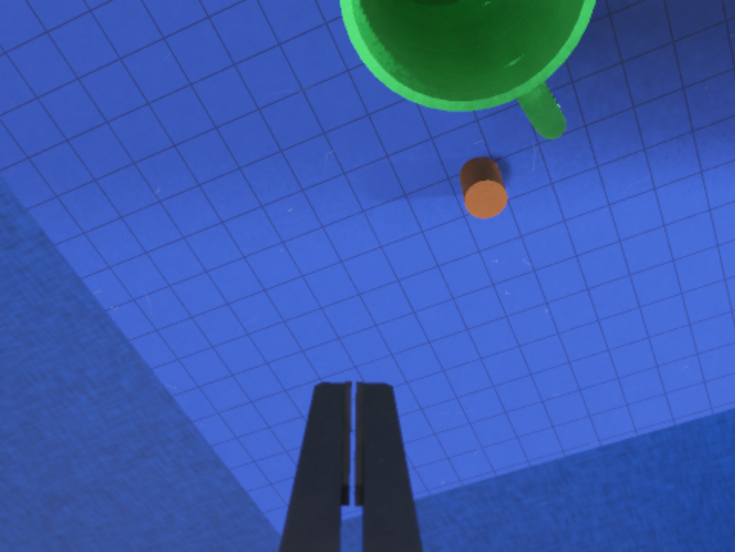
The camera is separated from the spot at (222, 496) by 1750 millimetres.
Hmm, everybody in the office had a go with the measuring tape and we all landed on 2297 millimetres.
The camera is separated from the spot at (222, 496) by 2297 millimetres.
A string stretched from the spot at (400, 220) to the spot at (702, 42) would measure 200 millimetres.
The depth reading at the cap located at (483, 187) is 433 millimetres.
